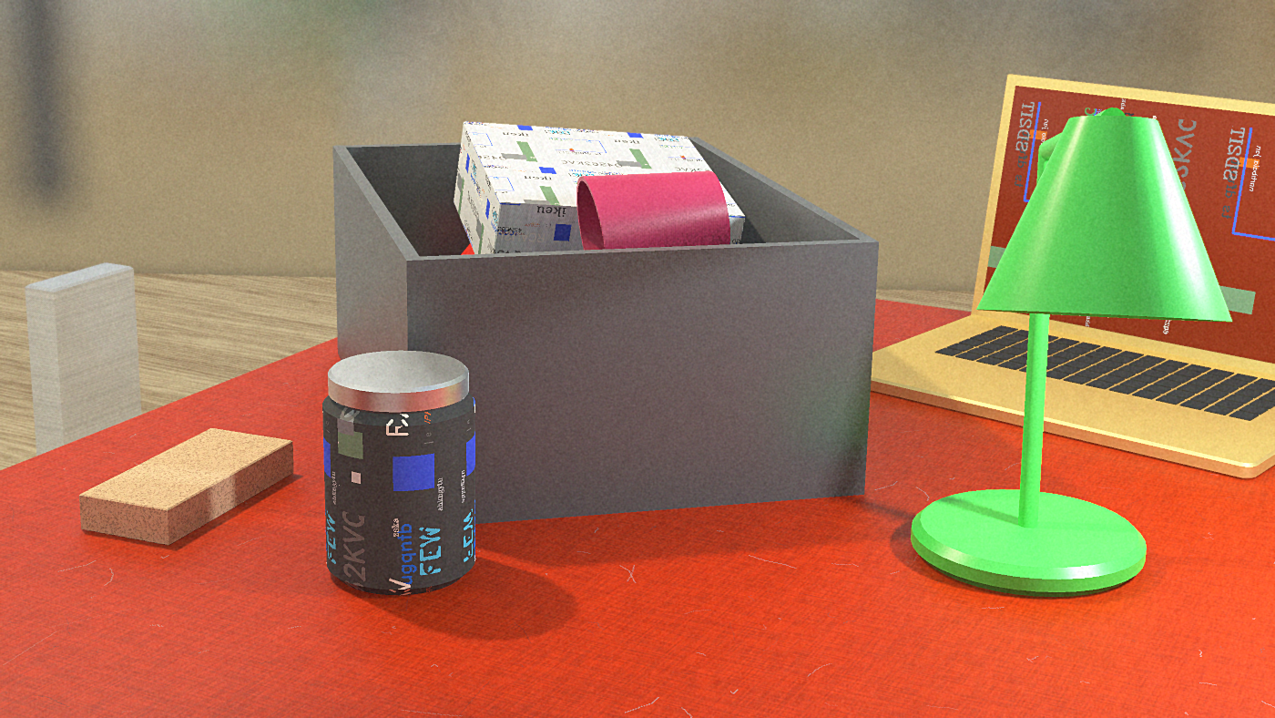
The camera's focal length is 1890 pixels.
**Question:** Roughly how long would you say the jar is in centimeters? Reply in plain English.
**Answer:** I make the jar about 13.9 cm.

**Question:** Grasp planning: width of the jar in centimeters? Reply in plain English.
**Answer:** I'd estimate 8.4 cm.

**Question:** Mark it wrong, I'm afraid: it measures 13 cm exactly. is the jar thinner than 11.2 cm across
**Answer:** Nope

